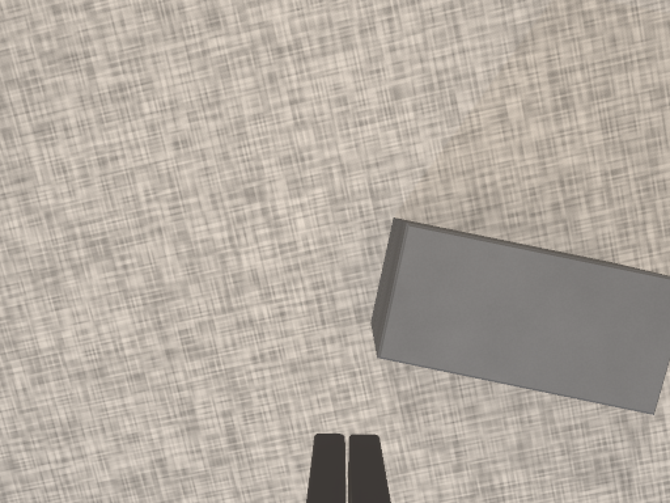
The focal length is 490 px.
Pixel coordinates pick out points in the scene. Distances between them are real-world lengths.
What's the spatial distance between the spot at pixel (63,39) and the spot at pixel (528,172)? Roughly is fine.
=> approximately 9 inches
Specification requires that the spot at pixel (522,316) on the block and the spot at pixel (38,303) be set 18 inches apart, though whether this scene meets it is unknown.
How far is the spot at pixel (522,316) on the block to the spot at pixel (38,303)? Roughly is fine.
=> approximately 9 inches
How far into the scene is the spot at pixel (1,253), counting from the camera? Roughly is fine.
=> approximately 10 inches
